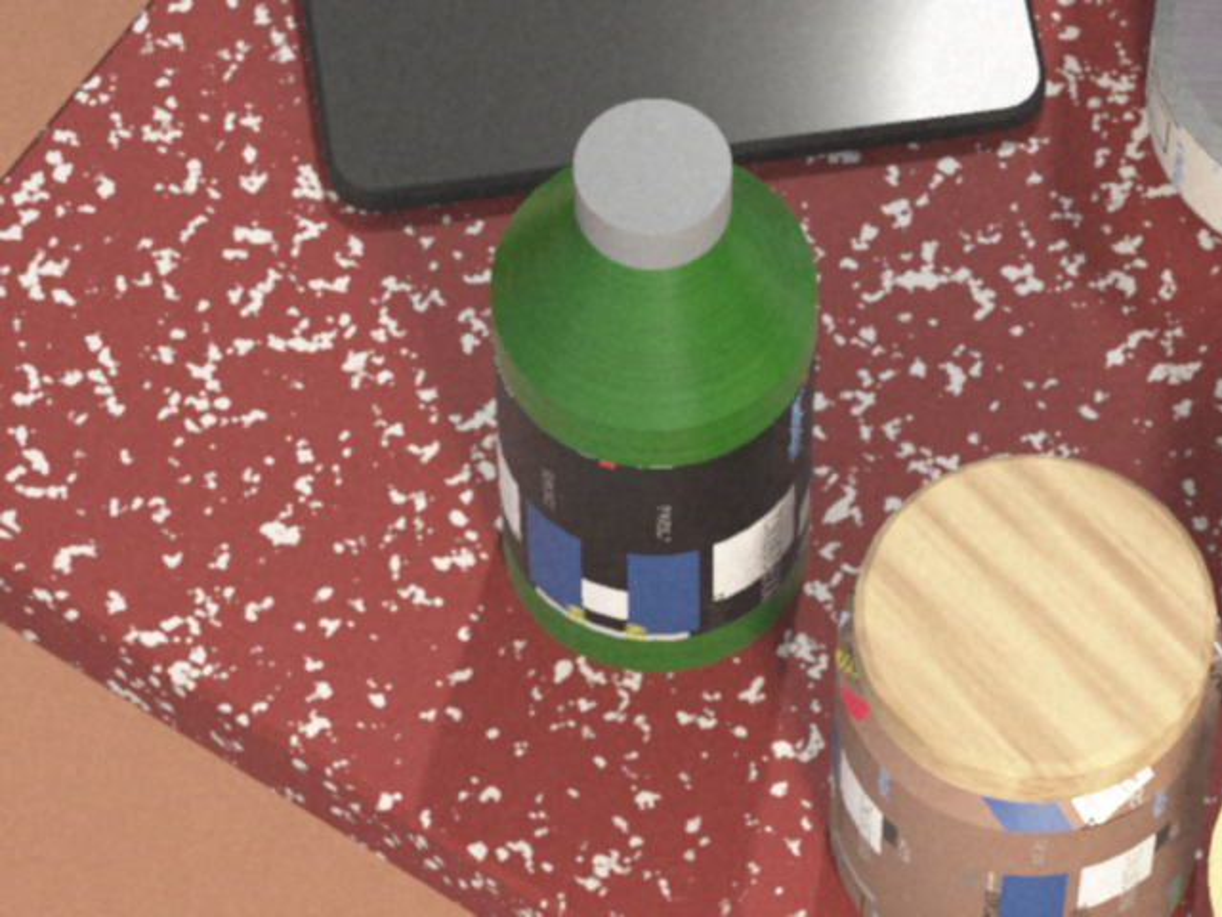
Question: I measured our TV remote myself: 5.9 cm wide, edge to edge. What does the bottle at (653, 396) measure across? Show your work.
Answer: Distance: about 131.1 cm
Opposite edges: (495, 385), (814, 385)
Size in the image = 814 - 495 = 319 px
Focal length: about 6670 px
True size = distance * size in the image / focal length = 131.1 * 319 / 6670 = 6.3 cm
